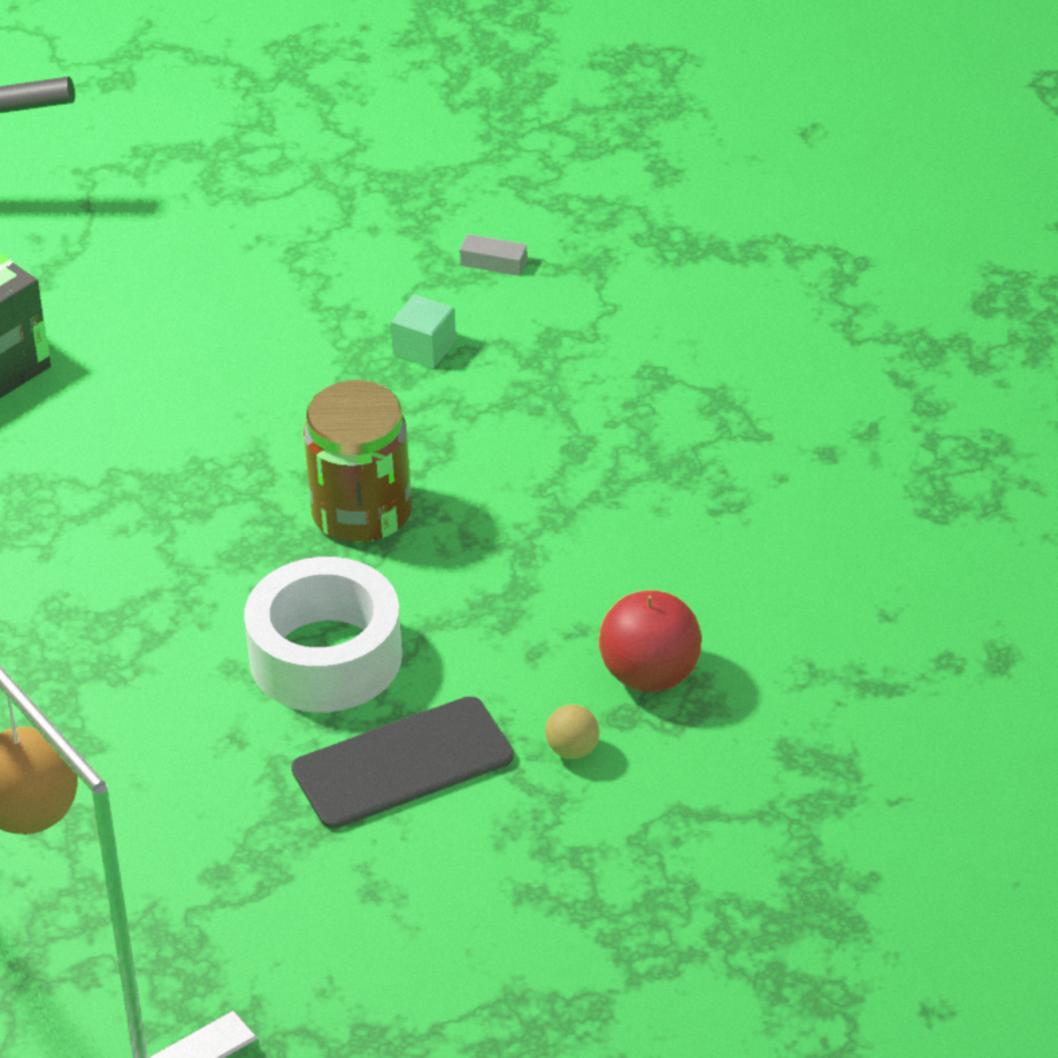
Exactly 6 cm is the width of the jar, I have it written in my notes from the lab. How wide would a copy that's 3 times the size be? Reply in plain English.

Going by the figure you gave, it's 18 cm.

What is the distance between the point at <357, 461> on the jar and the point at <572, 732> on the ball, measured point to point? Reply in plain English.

The straight-line distance between the point at <357, 461> on the jar and the point at <572, 732> on the ball is 22 cm.

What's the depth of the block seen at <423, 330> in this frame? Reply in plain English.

The depth of the block seen at <423, 330> is 255 cm.

